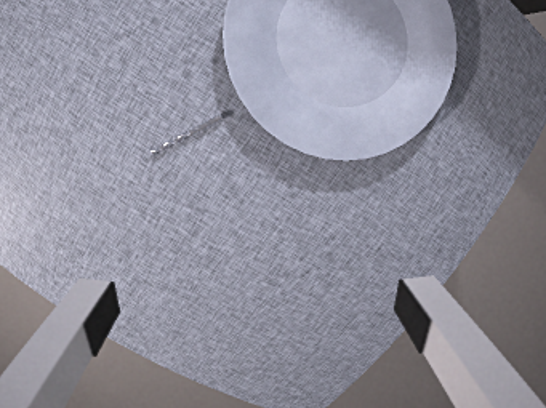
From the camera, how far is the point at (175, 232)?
Looks like 40.5 cm.
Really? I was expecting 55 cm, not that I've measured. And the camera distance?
That's 40.5 cm.
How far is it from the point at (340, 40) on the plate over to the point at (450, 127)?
Estimated: 16.8 cm.
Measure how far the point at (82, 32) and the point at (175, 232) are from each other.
They're about 25 cm apart.
